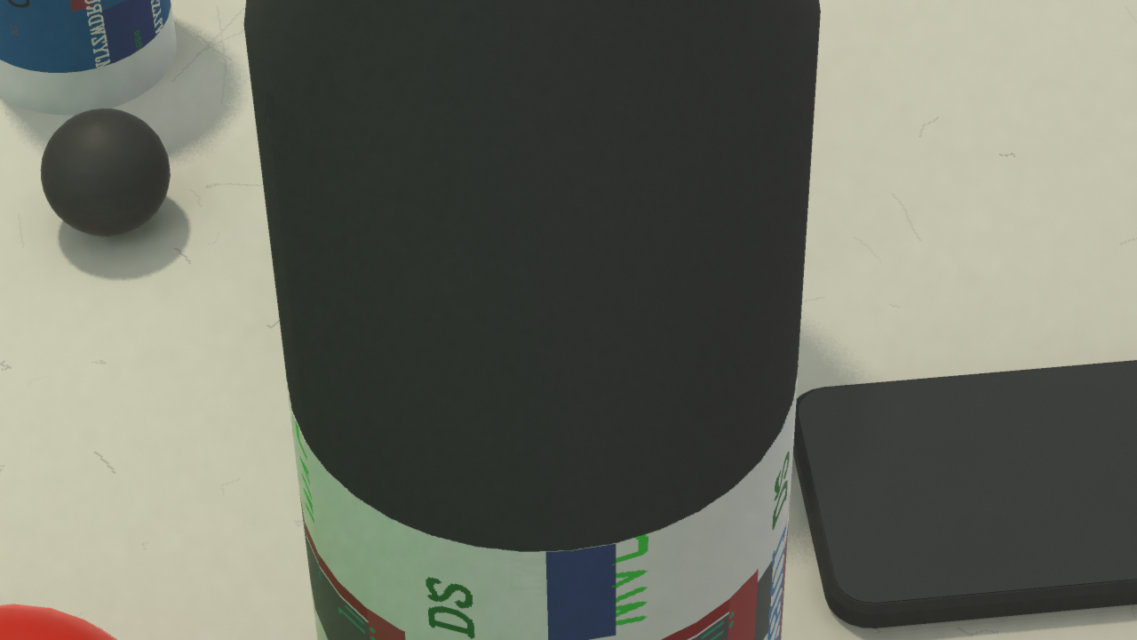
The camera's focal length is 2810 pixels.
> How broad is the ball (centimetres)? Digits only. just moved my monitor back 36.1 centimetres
3.2
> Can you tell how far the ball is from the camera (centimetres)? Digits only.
71.1
